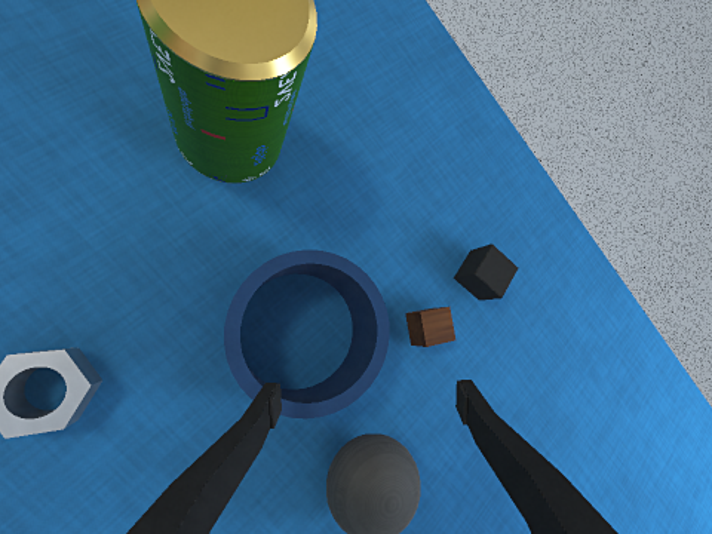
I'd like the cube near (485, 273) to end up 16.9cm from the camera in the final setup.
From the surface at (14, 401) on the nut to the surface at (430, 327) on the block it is 23cm.
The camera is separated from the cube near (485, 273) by 27.5cm.
